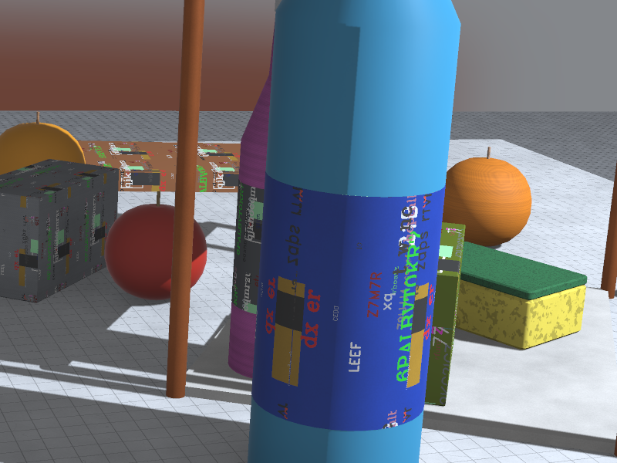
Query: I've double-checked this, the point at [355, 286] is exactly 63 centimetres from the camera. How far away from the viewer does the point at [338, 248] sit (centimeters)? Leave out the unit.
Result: 62.6
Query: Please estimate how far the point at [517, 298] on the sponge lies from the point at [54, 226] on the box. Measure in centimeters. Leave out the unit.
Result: 32.2
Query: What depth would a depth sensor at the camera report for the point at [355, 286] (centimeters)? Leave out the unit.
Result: 63
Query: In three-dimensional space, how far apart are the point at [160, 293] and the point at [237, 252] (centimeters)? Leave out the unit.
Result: 15.3
